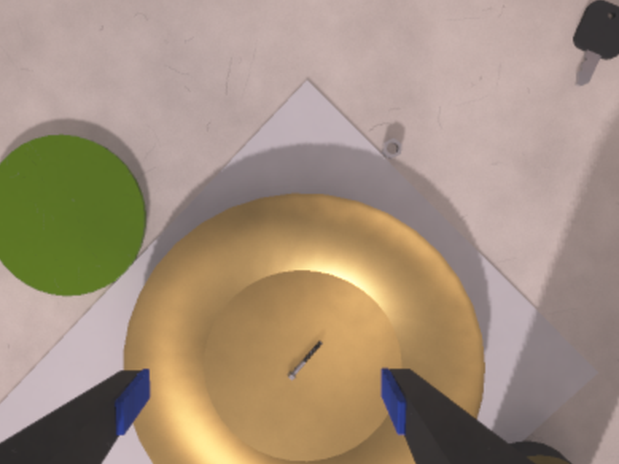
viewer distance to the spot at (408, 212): 10 inches
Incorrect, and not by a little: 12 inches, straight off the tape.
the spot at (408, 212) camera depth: 12 inches
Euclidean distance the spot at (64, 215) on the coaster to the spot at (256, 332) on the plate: 6 inches
